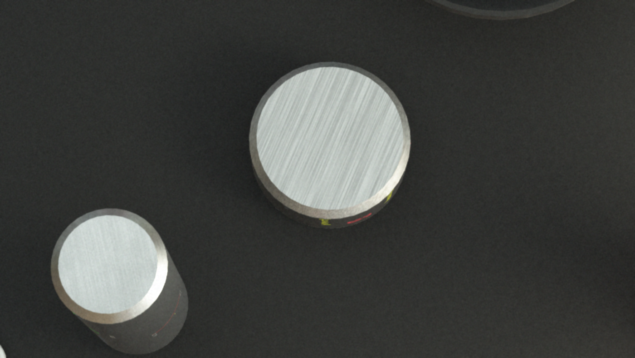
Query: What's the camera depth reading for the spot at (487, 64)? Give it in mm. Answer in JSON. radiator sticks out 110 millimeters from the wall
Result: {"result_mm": 884}
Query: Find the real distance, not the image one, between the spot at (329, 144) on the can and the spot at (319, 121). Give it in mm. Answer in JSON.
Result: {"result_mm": 13}
